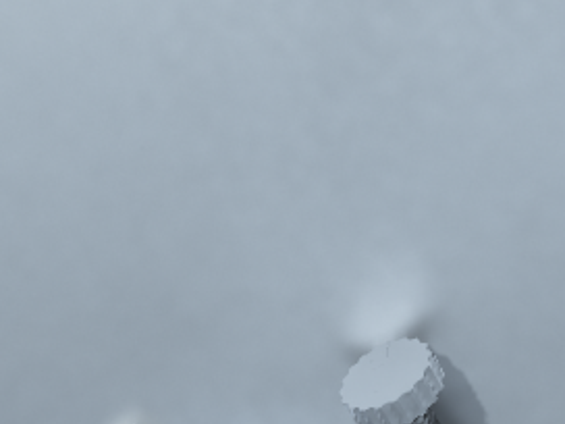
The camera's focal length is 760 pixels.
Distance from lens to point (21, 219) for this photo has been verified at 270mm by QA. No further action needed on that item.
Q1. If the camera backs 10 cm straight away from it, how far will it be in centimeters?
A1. 37 cm.

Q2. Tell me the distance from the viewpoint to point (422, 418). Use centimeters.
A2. 26 cm.

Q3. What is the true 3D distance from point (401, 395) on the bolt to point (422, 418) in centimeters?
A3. 2.3 cm.

